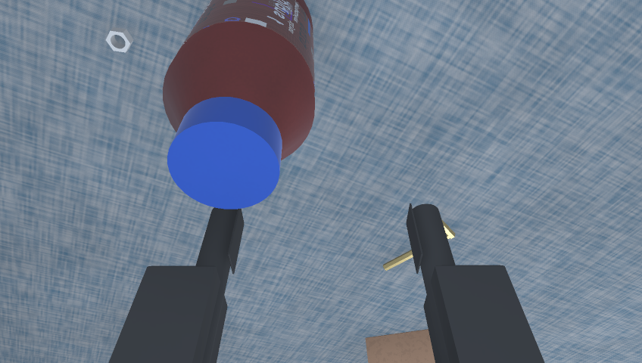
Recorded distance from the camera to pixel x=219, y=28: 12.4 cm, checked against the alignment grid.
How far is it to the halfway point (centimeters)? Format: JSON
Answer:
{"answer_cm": 6.2}
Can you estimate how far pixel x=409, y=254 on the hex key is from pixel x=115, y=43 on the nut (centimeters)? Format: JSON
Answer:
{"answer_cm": 22.7}
